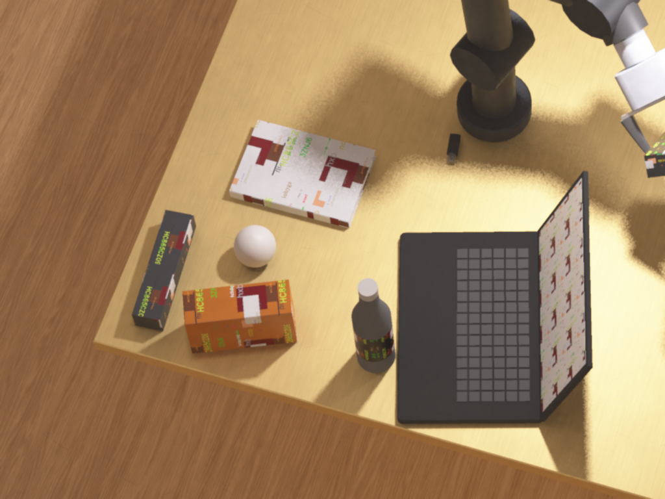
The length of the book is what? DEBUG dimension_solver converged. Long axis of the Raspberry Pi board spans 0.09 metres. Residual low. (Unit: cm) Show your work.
Distance ≈ 418.0 cm
Edge pixels: (243, 157), (363, 189)
Apparent size = √((363 − 243)² + (189 − 157)²) = 124 px
Focal length ≈ 2610 px
Real size = distance × apparent size / focal length = 418.0 × 124 / 2610 = 19.9 cm
